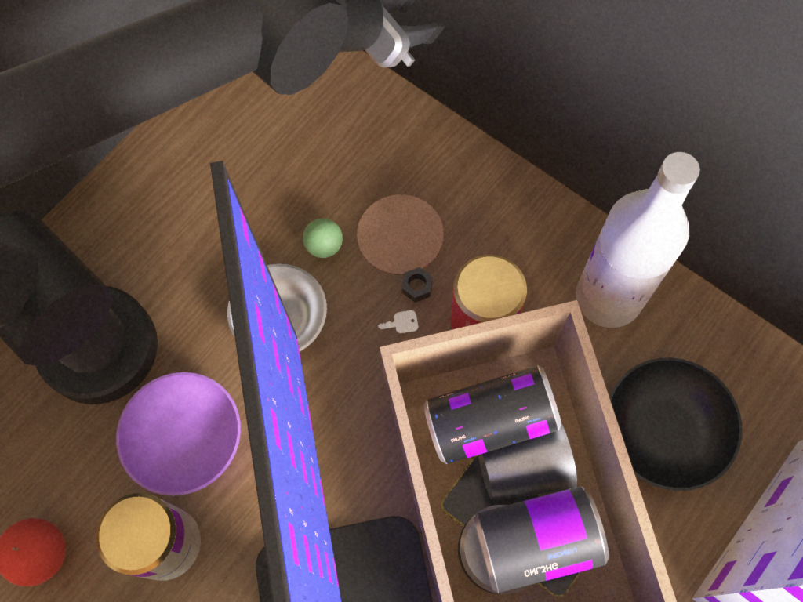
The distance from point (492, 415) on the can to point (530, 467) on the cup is 0.07 meters.
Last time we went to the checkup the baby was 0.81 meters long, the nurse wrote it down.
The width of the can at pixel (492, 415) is 0.06 meters.
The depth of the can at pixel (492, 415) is 0.86 meters.
